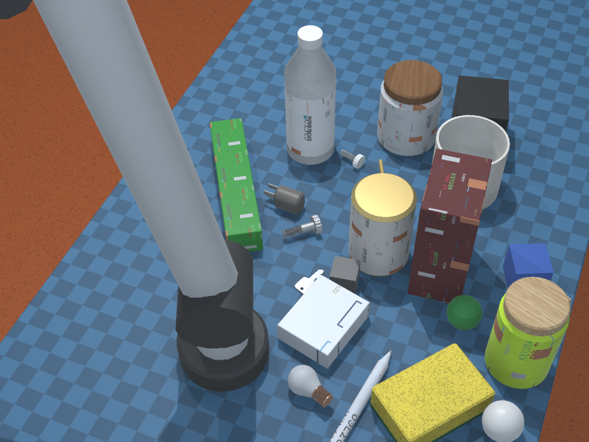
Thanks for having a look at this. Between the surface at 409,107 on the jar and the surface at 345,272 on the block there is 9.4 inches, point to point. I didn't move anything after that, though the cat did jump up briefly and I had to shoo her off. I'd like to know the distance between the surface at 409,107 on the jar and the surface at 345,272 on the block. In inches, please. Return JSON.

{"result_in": 9.4}

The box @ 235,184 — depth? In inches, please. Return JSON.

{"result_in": 42}

